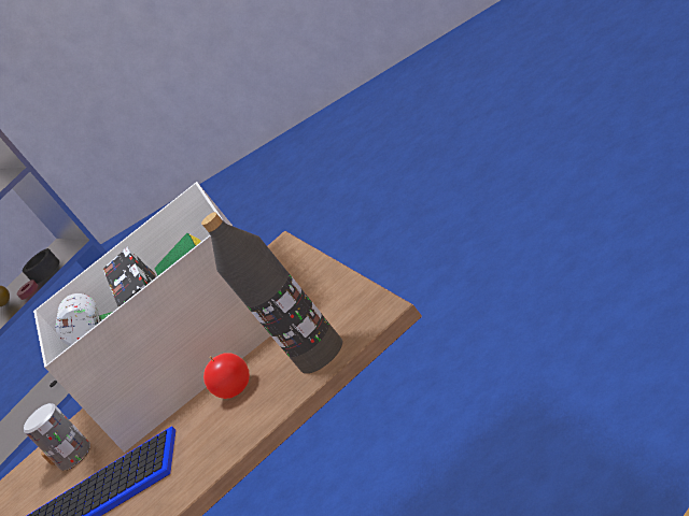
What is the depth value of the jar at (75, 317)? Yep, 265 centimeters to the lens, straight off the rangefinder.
265 centimeters
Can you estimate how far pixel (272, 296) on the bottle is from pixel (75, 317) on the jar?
49 centimeters
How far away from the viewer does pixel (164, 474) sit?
243 centimeters
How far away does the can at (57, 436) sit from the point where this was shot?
266 centimeters
